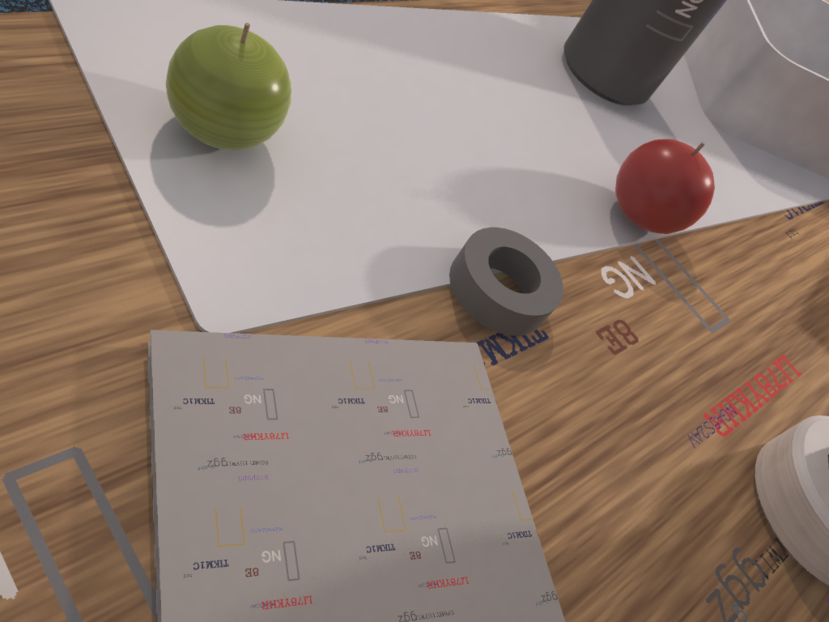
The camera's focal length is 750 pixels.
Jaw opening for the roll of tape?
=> approx. 5.8 centimeters
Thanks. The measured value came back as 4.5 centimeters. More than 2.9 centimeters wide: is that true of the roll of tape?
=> yes
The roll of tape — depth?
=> approx. 30 centimeters
